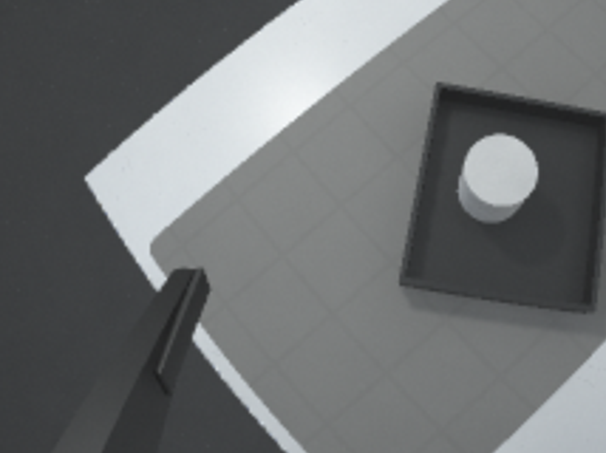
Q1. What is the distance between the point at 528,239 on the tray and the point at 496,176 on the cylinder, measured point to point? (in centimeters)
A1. 6.4 cm

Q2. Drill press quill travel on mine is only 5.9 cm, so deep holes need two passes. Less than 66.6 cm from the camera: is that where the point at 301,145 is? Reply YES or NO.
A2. YES

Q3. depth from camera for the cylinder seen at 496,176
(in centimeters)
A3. 32.5 cm

